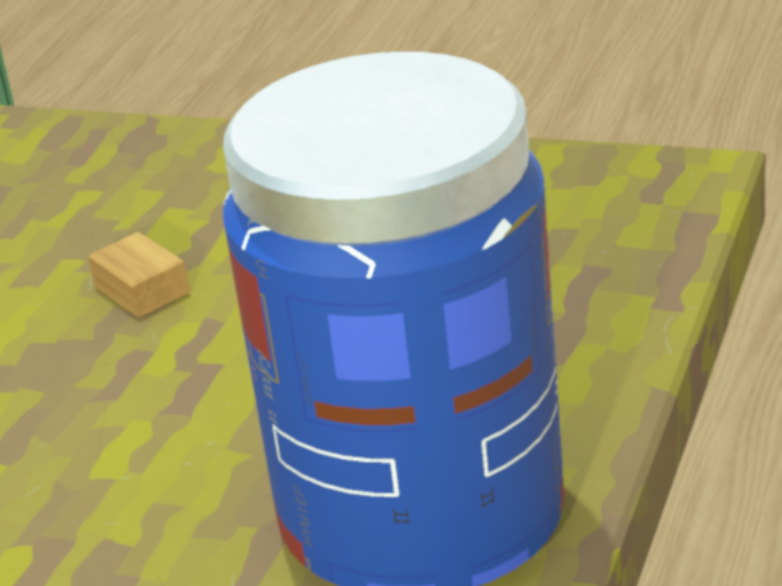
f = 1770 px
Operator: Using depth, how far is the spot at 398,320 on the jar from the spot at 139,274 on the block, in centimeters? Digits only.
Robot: 18.9
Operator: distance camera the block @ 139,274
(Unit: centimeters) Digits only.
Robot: 56.5
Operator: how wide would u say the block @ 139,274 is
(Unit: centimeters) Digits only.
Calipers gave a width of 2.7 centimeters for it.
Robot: 2.7
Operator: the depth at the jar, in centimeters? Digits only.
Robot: 38.7
